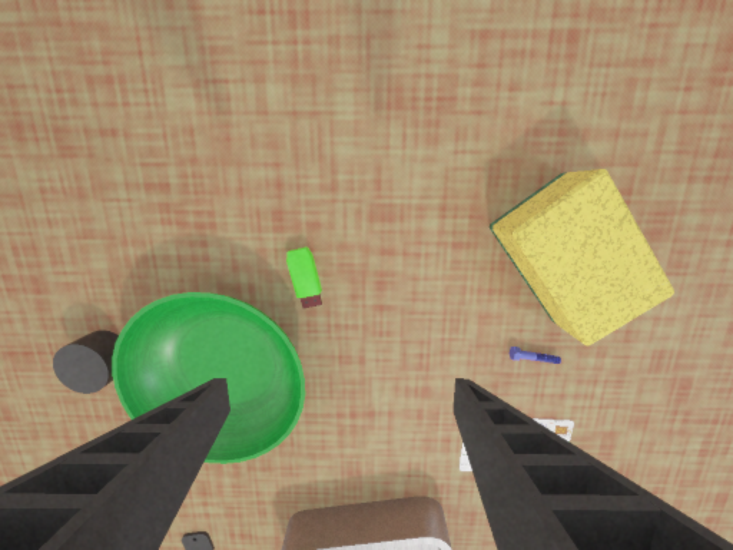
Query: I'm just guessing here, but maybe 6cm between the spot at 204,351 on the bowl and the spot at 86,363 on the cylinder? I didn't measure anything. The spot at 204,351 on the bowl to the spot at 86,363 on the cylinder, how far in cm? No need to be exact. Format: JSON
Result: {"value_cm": 8}
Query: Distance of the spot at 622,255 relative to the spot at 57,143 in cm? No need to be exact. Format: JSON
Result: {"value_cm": 36}
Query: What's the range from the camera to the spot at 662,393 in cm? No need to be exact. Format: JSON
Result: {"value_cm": 25}
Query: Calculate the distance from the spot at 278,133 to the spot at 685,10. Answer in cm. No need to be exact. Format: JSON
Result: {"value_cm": 25}
